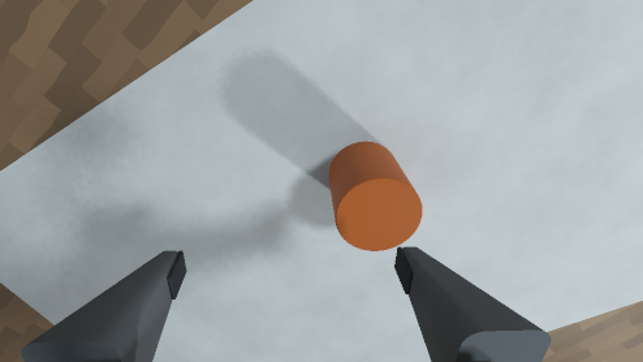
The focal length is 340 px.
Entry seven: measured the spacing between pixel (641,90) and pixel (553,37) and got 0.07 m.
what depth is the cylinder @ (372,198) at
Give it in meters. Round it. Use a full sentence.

Seen from the camera, the cylinder @ (372,198) lies at a depth of 0.18 m.

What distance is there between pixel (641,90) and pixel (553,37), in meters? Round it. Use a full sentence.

Taking depth into account, pixel (641,90) and pixel (553,37) are 0.07 m apart.

